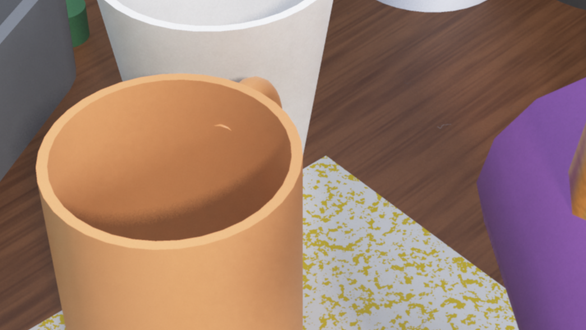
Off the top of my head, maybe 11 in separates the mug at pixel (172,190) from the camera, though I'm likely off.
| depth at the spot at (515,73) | 20.5 in |
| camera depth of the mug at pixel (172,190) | 15.1 in |
